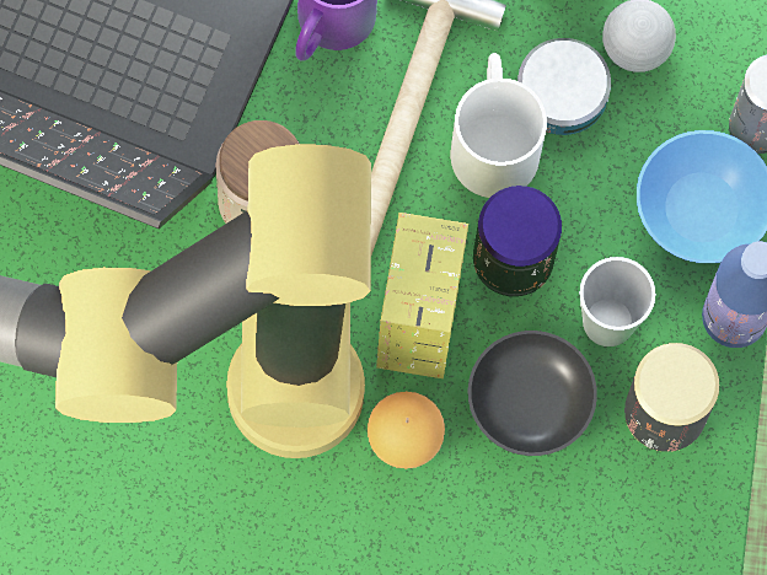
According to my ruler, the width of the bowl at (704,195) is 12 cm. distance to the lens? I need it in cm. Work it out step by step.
True size ≈ 12.0 cm (given)
Endpoints: (645, 226), (763, 163)
Apparent size = √((763 - 645)² + (226 - 163)²) = 134 px
Focal length ≈ 3750 px
Depth = focal length × true size / apparent size = 3750 × 12.0 / 134 = 335.8 cm
